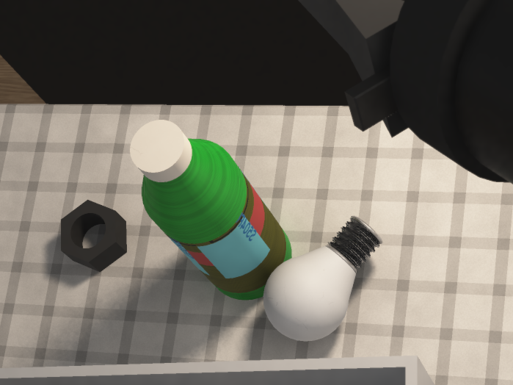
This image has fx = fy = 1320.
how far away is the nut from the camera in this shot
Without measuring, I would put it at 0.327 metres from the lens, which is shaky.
The nut sits about 0.876 metres away.
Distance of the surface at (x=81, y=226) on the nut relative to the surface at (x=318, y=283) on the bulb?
It comes to 0.187 metres.
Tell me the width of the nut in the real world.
Looks like 0.043 metres.
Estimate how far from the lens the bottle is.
The camera is 0.717 metres from the bottle.
